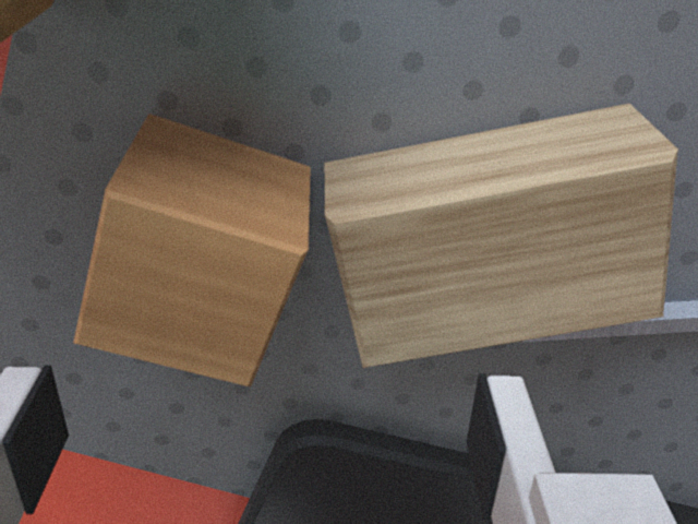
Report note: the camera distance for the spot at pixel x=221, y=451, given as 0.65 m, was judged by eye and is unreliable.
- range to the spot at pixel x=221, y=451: 0.17 m
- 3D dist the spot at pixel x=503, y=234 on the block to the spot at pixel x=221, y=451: 0.1 m
